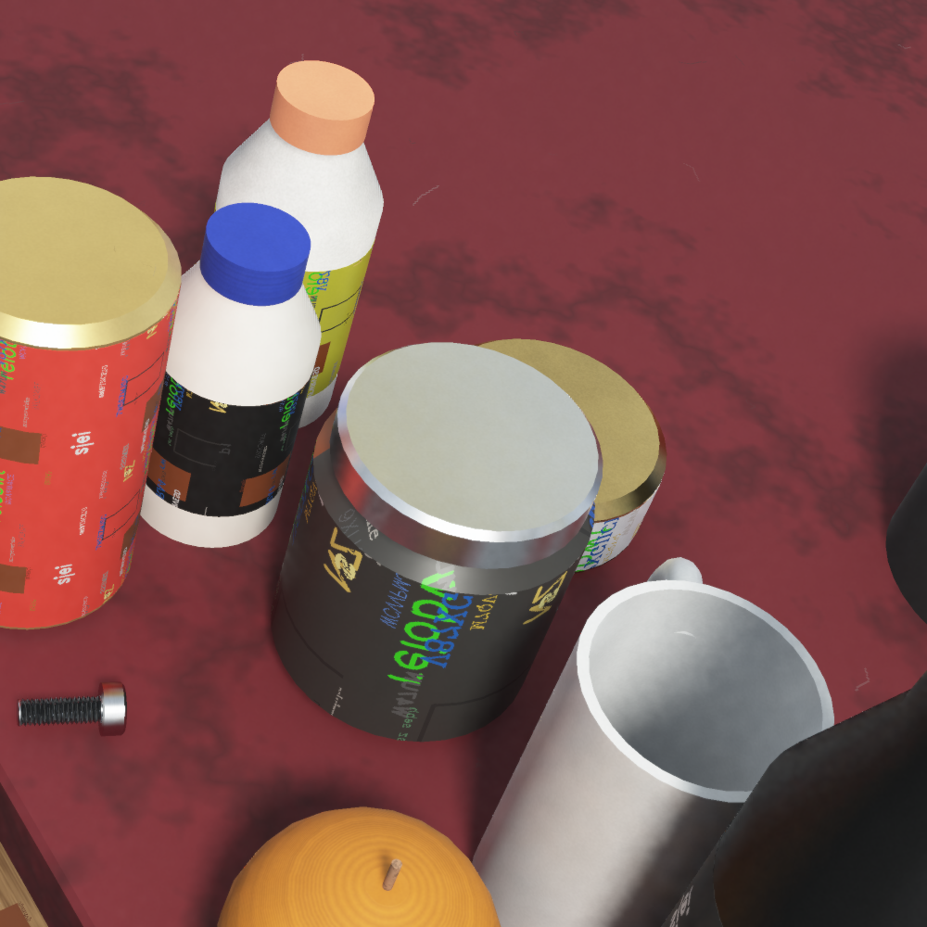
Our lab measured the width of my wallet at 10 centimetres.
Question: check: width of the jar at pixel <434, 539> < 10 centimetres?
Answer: Yes.

